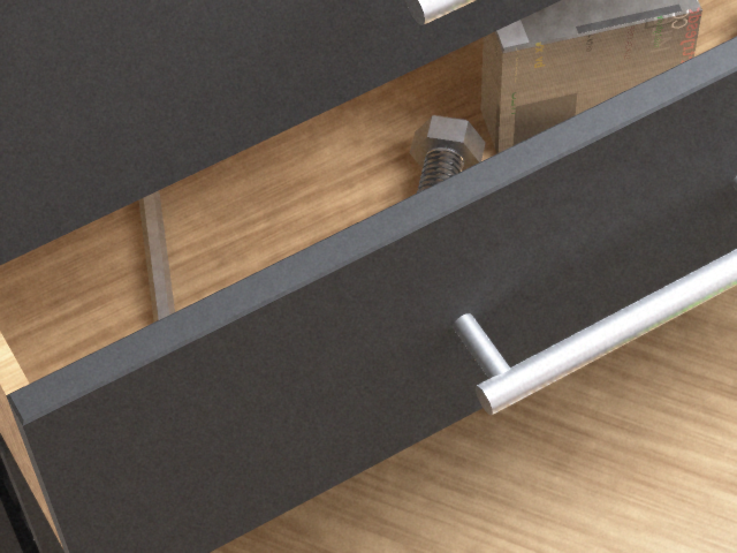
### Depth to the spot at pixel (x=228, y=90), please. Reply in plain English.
About 57.2 cm from the camera.

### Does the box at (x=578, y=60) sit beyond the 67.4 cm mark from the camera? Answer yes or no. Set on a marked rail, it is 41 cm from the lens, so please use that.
No.

